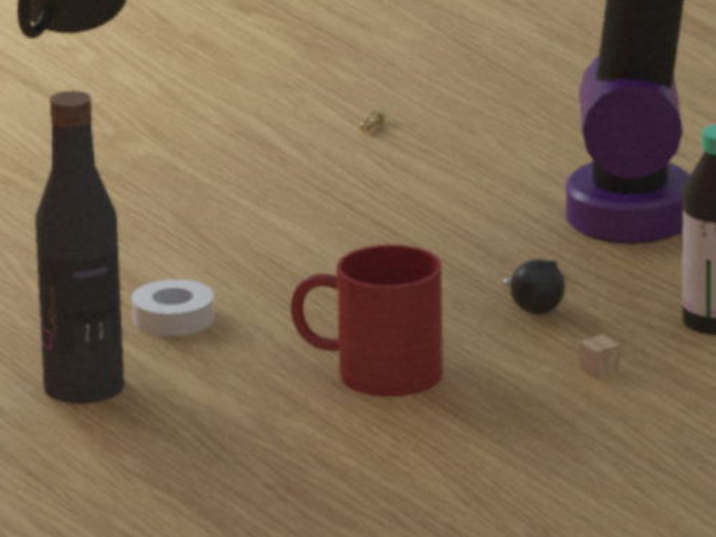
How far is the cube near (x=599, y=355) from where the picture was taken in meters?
Its depth is about 3.52 m.
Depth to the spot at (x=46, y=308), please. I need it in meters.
I'd estimate 3.48 m.
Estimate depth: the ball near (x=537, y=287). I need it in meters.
It's 3.6 m away.
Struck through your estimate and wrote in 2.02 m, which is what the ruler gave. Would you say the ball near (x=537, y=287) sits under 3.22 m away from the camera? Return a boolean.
true
